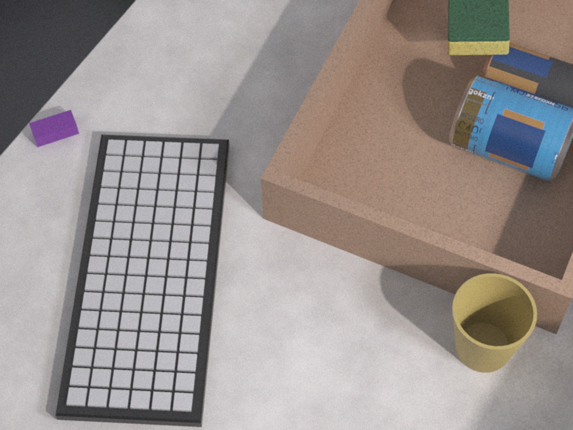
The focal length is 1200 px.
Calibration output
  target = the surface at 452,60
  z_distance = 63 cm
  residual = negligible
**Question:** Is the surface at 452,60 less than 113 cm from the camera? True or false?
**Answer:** true

